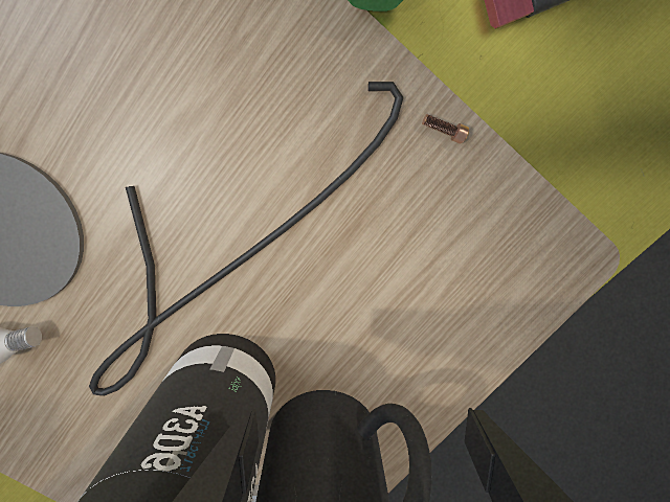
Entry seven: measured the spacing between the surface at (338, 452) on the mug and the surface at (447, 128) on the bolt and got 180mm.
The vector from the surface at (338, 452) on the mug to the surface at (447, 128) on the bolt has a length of 180mm.
